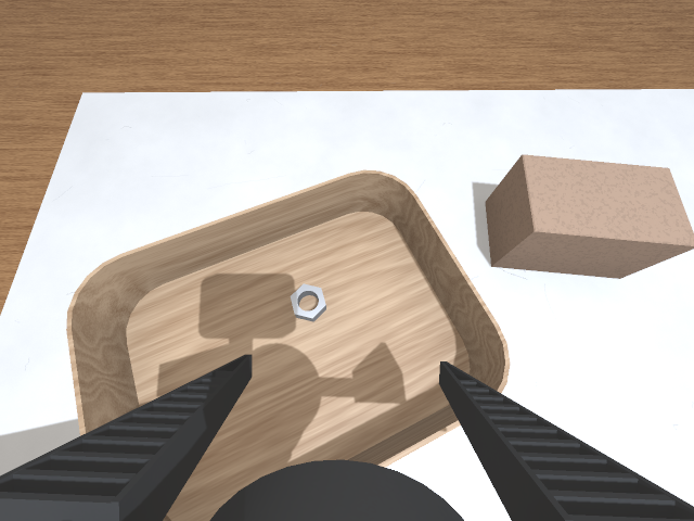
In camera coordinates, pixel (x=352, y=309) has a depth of 10.5 inches.
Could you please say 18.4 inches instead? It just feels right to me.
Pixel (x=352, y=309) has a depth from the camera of 10.5 inches.
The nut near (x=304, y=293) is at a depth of 10.3 inches.
